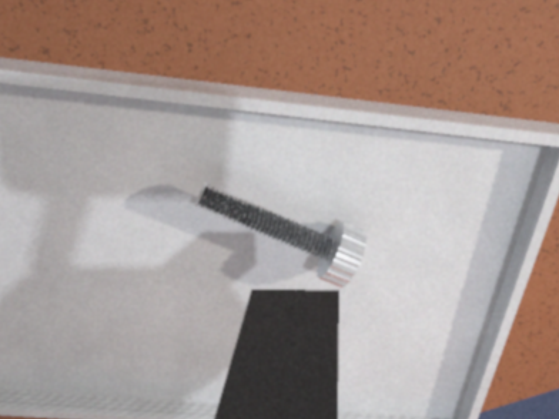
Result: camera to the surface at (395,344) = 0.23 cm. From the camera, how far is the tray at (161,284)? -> about 0.227 metres
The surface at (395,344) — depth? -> About 0.234 metres, going by the photo. Is 0.23 cm a typo?
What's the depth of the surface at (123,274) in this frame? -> about 0.226 metres
